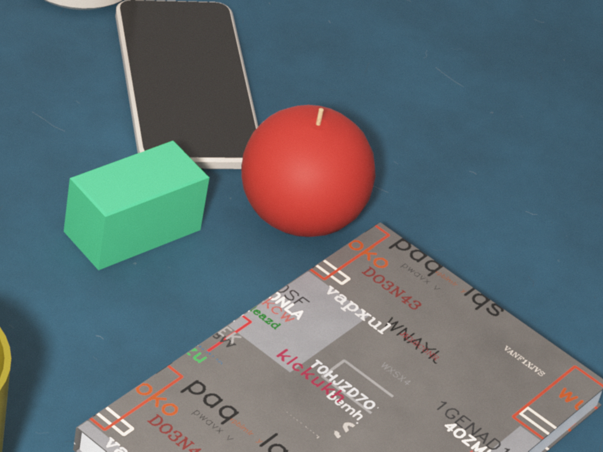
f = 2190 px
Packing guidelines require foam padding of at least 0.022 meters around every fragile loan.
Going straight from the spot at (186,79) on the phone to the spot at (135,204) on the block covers 0.155 meters.
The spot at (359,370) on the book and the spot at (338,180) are 0.111 meters apart.
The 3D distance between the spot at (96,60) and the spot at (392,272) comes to 0.243 meters.
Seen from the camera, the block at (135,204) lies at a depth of 1.152 meters.
